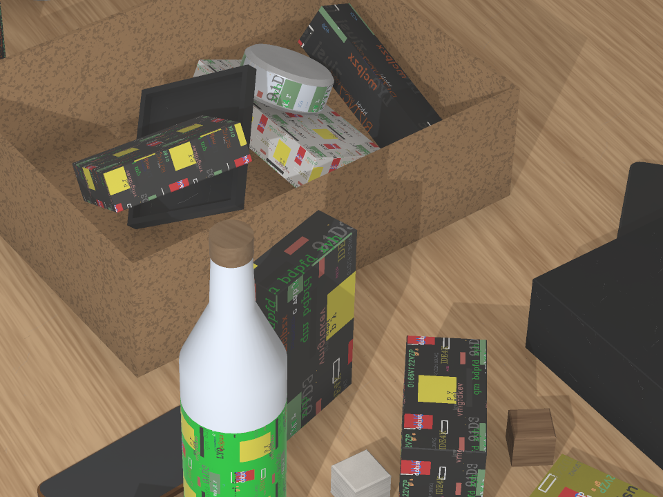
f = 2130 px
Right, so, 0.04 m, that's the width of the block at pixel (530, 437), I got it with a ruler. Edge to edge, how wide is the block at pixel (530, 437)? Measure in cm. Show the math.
True span ≈ 4.0 cm (your figure)
There's nothing to calculate: the width is 4.0 cm.
